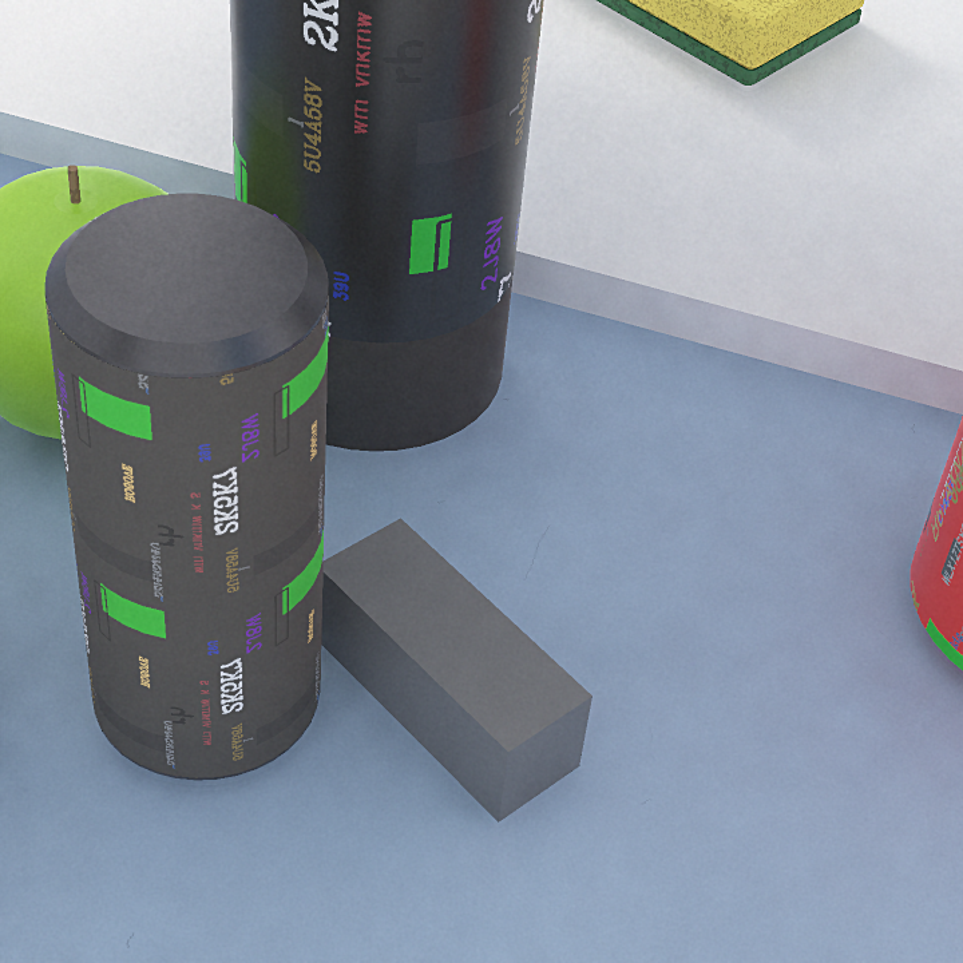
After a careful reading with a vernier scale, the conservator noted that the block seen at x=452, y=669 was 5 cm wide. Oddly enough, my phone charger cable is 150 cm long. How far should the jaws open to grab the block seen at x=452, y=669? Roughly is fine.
5 cm
